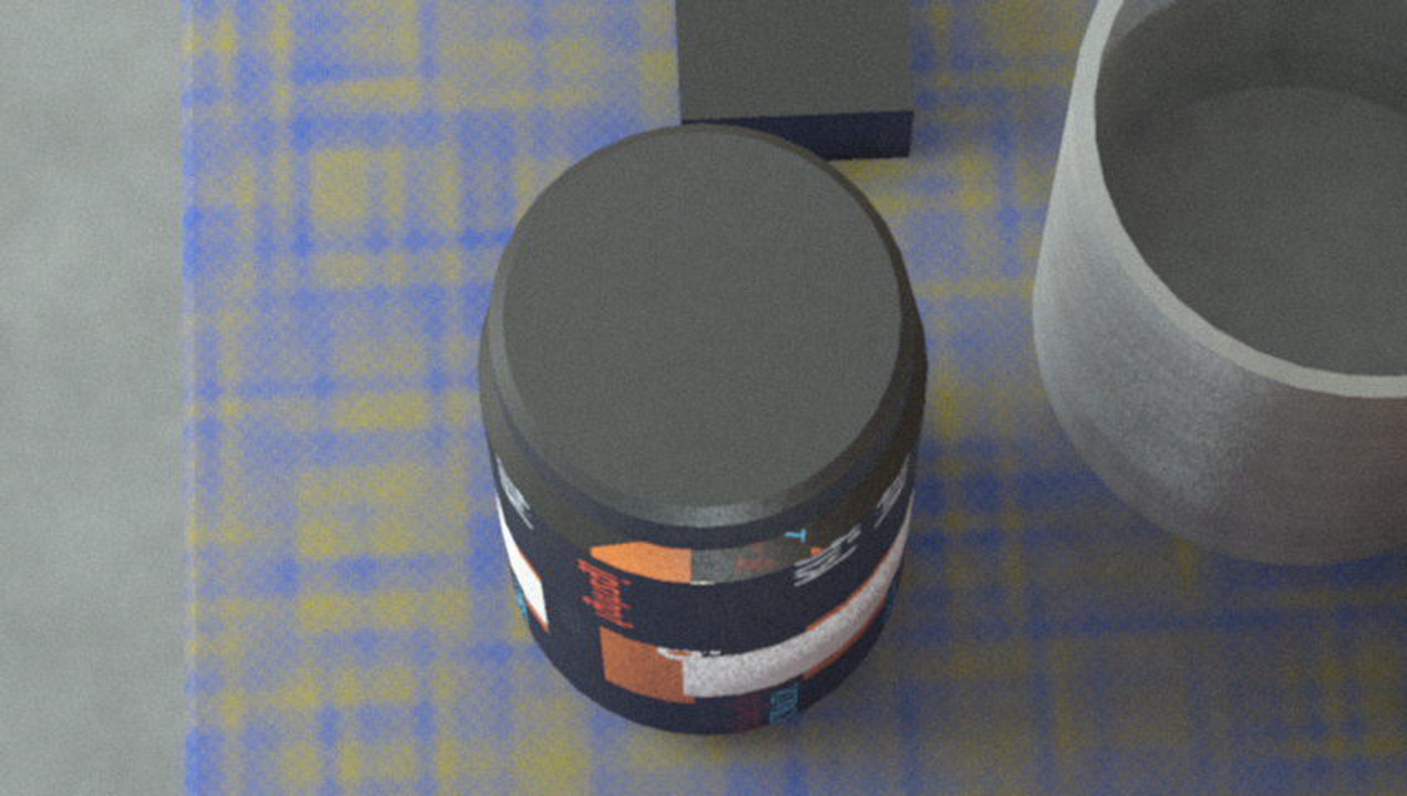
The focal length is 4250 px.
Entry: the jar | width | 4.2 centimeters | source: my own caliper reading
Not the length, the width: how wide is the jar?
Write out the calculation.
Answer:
Real size = 4.2 cm (from the question)
So the width is 4.2 cm.
